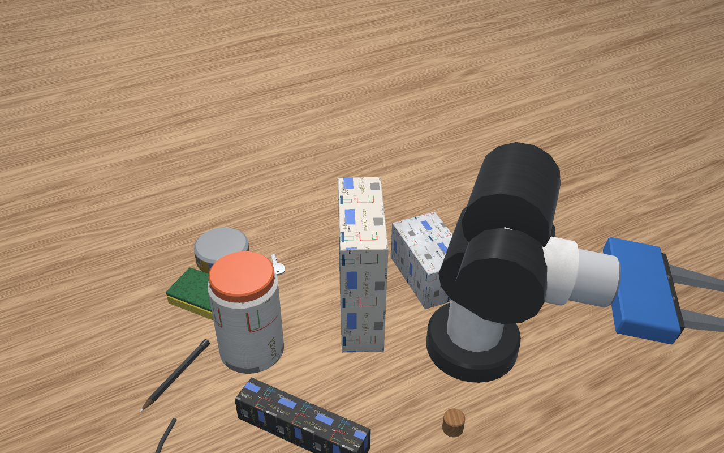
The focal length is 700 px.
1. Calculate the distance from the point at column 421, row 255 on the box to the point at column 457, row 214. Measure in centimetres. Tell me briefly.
Looks like 21.4 cm.
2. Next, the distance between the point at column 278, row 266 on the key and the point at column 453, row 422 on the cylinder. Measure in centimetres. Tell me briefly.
~38.9 cm
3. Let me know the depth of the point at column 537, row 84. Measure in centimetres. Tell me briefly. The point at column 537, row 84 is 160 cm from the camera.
Based on your figure, 160 cm.
